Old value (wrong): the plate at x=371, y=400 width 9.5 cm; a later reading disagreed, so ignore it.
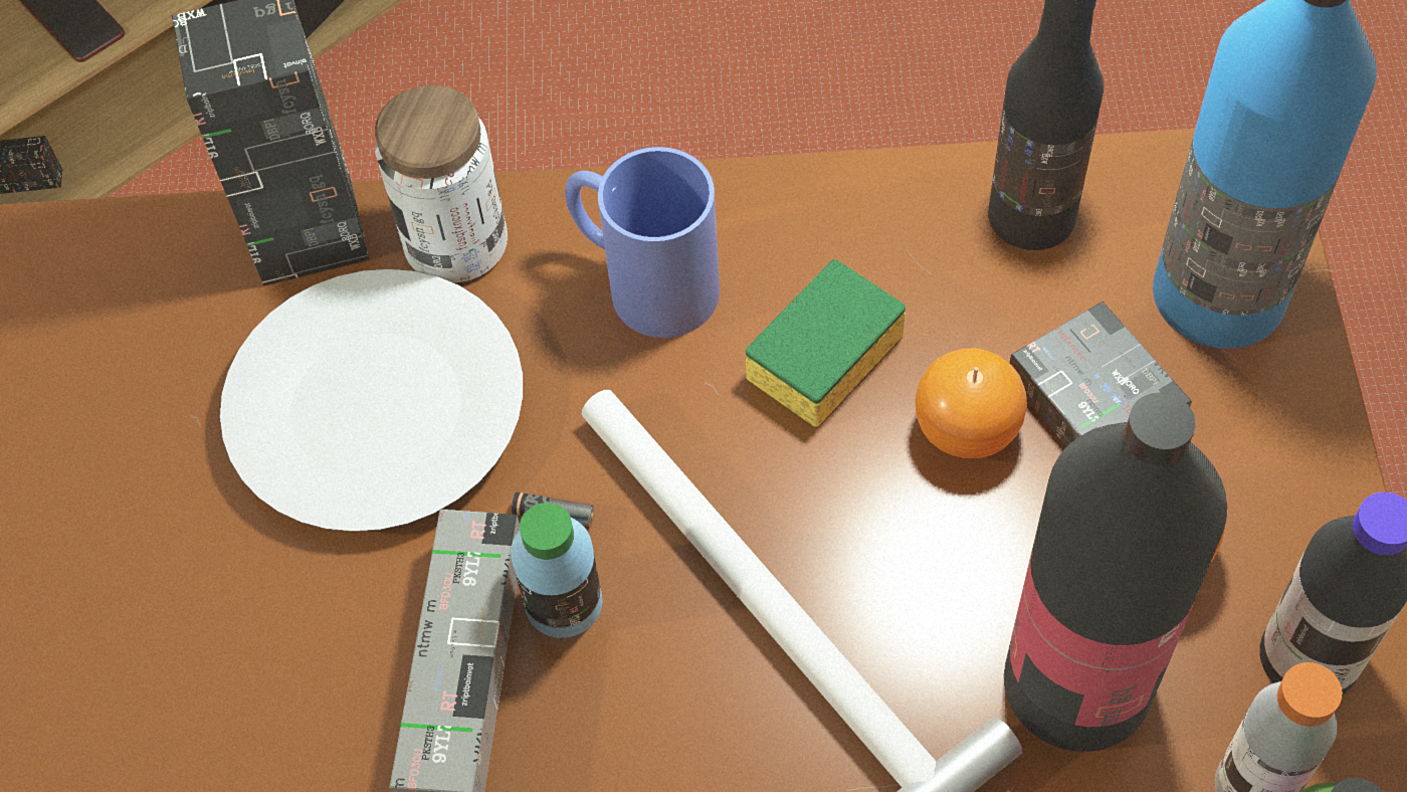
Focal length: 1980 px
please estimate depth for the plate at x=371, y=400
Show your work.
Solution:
Physical size: about 19.5 cm
Edge pixels: (228, 453), (515, 346)
Size in the image = sqrt((515 - 228)^2 + (453 - 346)^2) = 306 px
Distance from the camera = focal length * physical size / size in the image = 1980 * 19.5 / 306 = 126.2 cm
